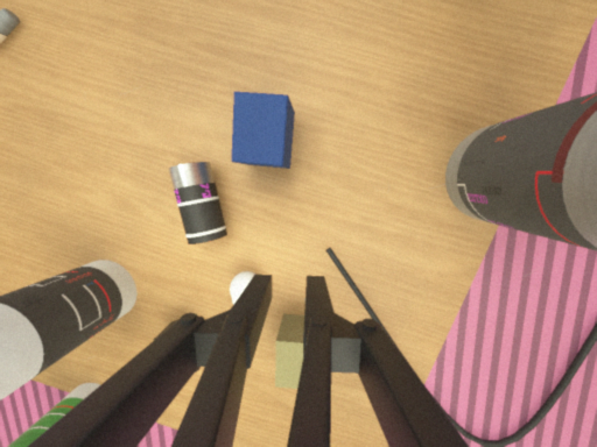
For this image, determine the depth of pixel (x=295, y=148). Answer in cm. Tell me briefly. About 17.1 cm.
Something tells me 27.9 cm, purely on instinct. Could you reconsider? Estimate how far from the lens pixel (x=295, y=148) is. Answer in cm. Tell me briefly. It's 17.1 cm away.
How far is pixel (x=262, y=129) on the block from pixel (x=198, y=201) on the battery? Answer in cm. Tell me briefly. I'd say 6 cm.
